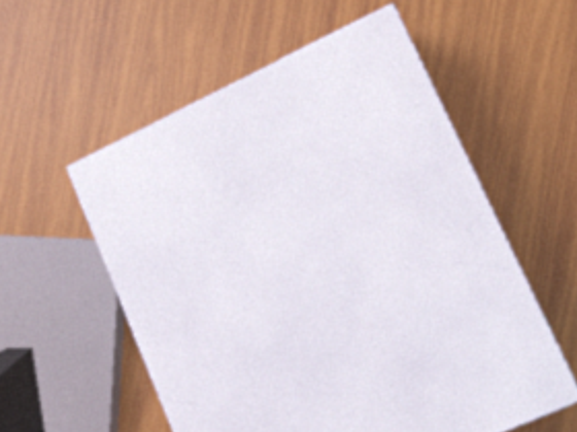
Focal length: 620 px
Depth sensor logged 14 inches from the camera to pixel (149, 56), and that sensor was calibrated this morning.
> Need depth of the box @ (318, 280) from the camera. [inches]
11.3 inches.
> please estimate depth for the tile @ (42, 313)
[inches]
13.9 inches.
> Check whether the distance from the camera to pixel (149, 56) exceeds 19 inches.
No.
